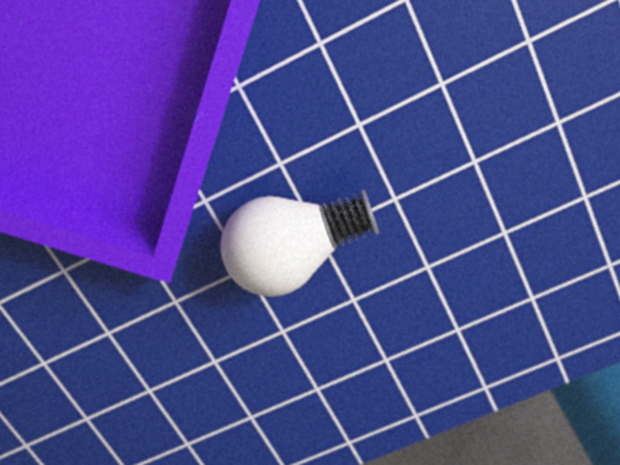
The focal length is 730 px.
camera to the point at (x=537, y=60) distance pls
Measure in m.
0.212
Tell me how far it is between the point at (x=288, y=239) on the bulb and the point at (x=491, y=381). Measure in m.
0.1
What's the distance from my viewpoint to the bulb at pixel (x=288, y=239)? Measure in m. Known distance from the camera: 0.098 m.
0.098
